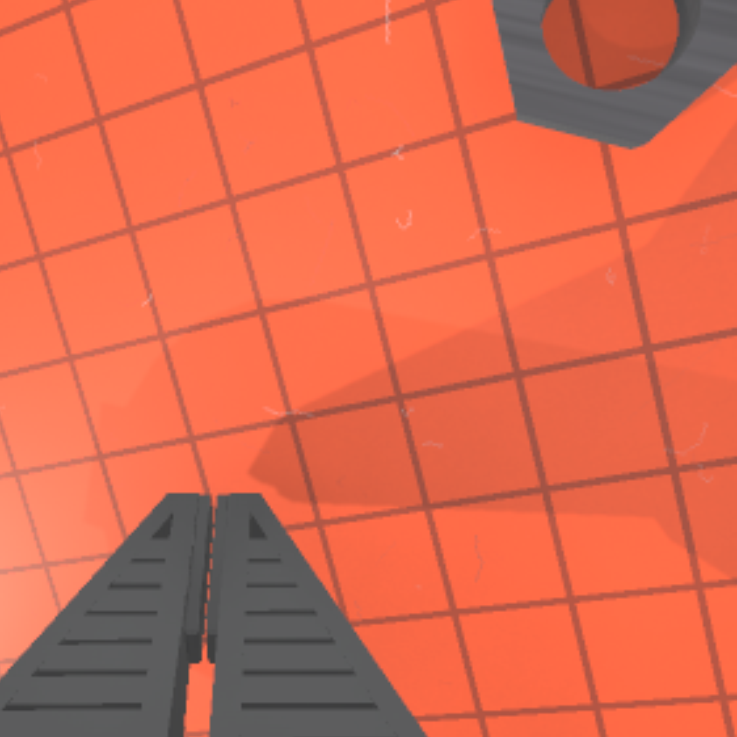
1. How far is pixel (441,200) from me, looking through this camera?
112 mm.
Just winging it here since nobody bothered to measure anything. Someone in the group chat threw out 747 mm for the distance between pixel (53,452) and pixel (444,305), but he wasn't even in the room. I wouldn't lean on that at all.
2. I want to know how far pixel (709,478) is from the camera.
114 mm.
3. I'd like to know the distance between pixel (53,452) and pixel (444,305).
71 mm.
